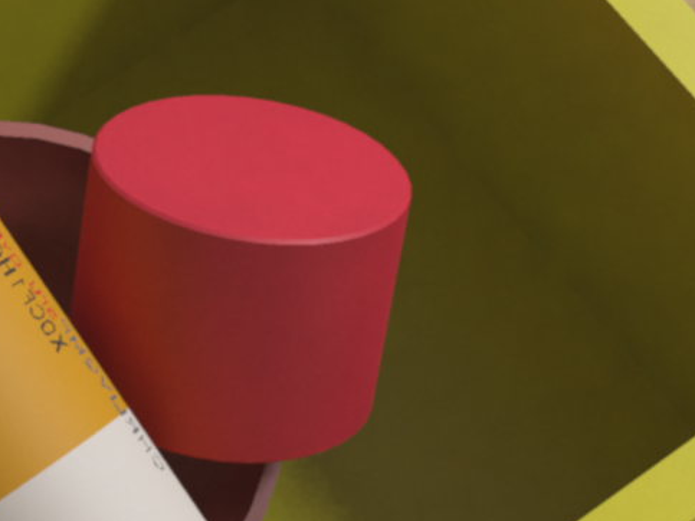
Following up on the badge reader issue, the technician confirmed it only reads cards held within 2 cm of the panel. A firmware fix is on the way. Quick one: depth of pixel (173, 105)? 57.6 cm
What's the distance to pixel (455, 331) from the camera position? 69.2 cm
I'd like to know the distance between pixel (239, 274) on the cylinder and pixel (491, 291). 16.9 cm
